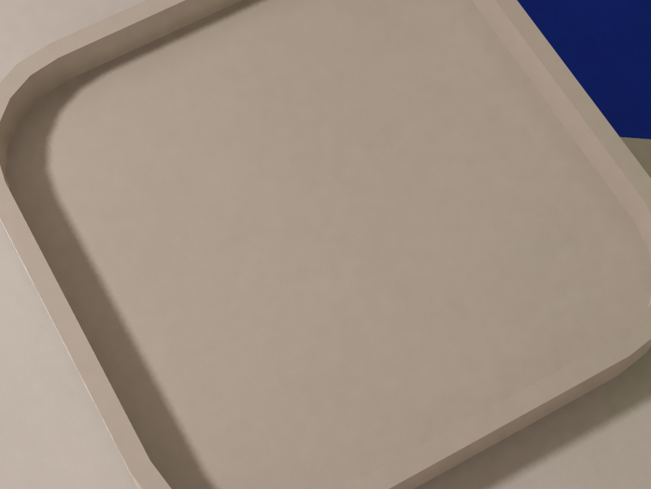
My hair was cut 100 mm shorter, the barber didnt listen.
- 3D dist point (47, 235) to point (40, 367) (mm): 40
